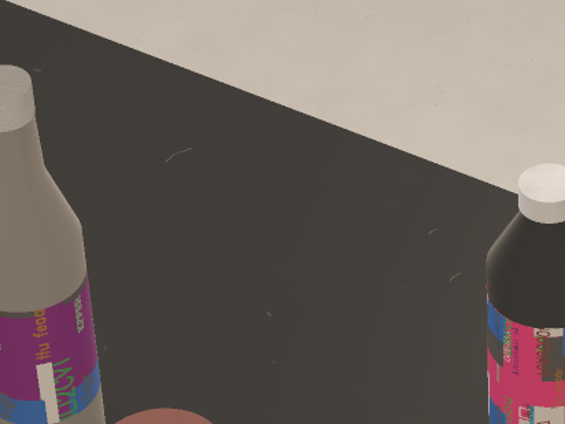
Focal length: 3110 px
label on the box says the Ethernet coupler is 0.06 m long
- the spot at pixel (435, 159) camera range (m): 2.79
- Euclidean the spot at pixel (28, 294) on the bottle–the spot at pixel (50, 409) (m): 0.08
